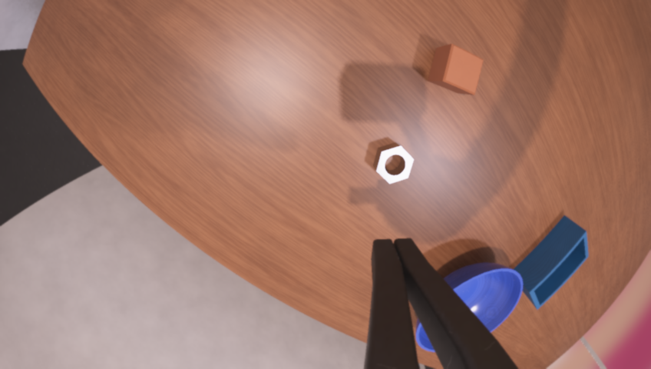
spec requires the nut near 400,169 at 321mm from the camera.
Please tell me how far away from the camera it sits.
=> Looks like 192mm.
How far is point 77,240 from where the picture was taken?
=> 346mm from the camera.
